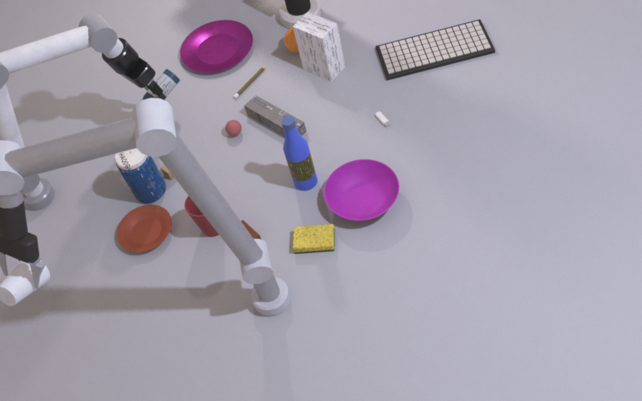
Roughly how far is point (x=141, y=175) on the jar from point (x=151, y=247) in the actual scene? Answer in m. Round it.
0.2 m.
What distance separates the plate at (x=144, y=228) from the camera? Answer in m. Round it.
1.9 m.
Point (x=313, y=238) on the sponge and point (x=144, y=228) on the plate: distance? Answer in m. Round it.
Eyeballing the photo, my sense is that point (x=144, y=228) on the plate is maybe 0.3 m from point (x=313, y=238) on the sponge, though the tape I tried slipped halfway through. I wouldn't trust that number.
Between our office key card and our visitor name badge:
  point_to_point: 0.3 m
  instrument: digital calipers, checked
0.4 m.
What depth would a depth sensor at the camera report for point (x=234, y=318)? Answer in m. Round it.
1.8 m.
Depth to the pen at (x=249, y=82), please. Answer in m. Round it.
2.2 m.
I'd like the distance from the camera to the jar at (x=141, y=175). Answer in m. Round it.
1.9 m.
